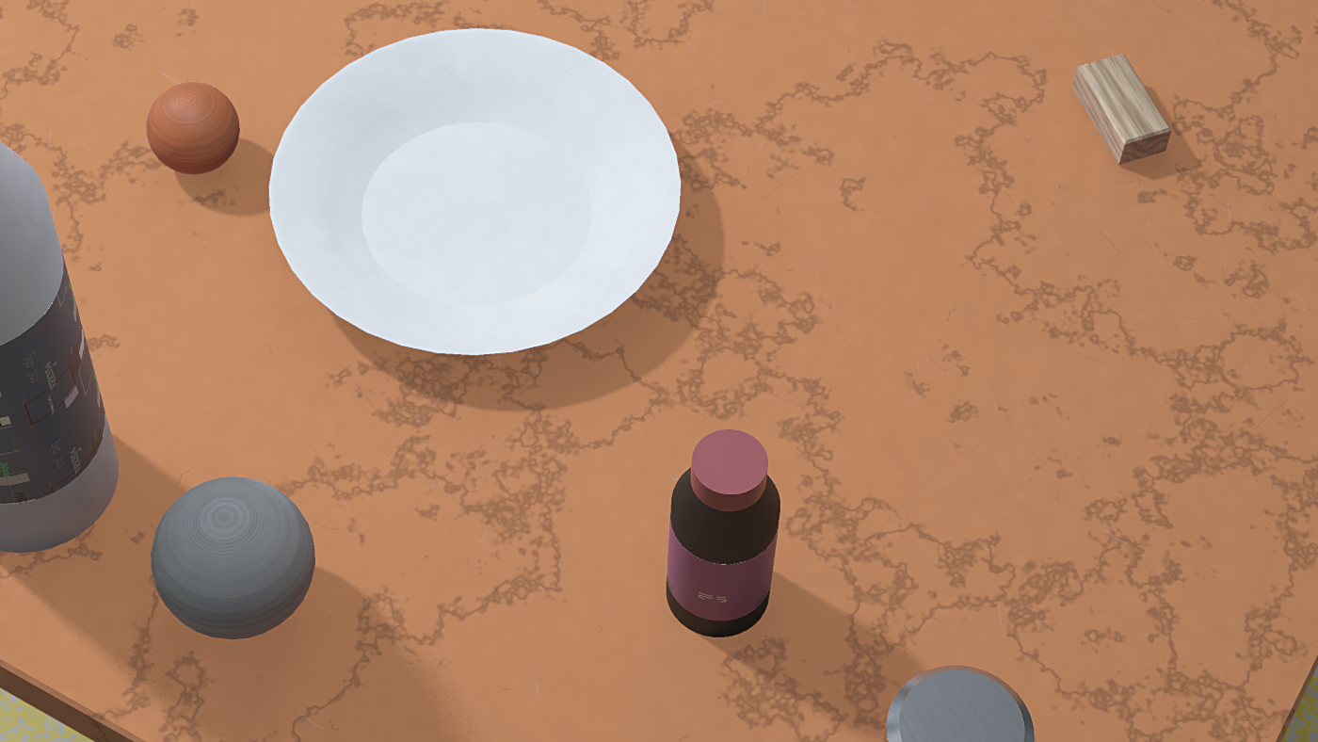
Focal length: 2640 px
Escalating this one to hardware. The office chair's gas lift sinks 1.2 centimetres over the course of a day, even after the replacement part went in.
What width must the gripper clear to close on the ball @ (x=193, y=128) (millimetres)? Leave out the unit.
42
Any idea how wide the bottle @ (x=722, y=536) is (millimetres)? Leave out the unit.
43
